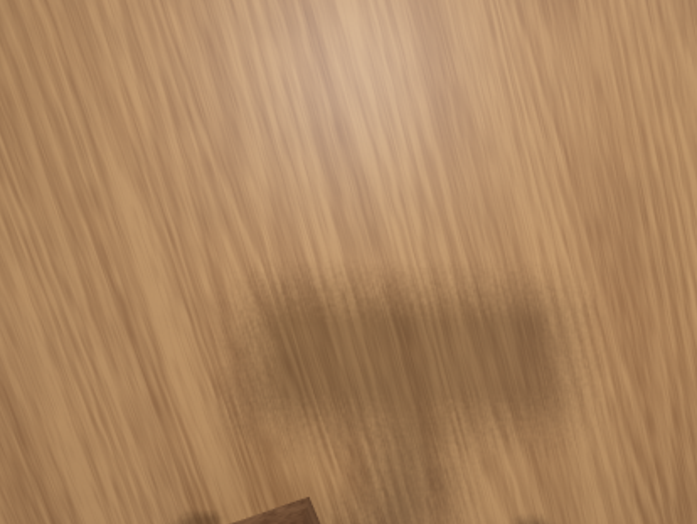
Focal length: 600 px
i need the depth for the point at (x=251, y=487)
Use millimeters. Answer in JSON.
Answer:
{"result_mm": 168}
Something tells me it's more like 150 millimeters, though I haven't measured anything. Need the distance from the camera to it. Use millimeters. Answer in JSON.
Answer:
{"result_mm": 168}
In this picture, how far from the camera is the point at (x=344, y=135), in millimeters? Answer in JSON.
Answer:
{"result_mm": 154}
